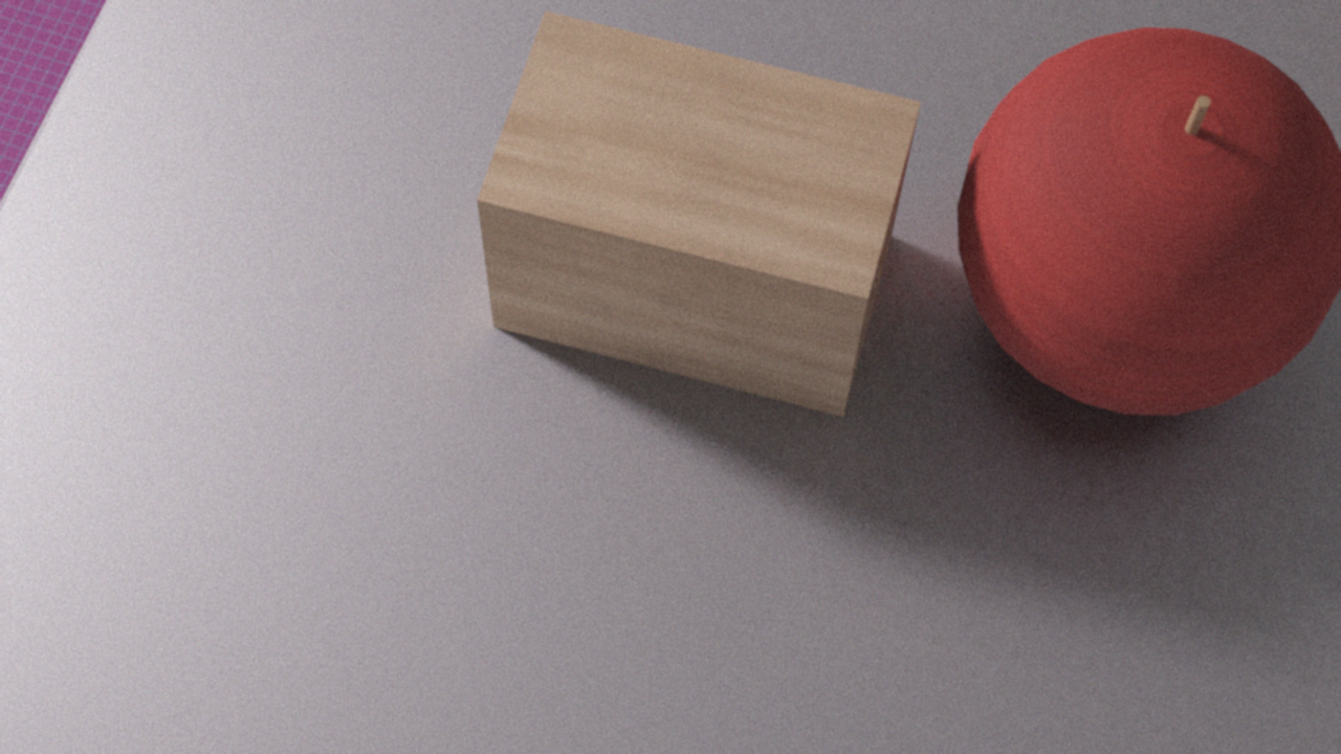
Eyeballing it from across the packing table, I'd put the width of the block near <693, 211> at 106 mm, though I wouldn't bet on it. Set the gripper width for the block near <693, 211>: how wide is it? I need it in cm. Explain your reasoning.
Distance from the camera ≈ 44.9 cm
Endpoints: (491, 158), (884, 260)
Apparent size = sqrt((884 - 491)^2 + (260 - 158)^2) = 406 px
Focal length ≈ 2250 px
True size = distance from the camera * apparent size / focal length = 44.9 * 406 / 2250 = 8.1 cm
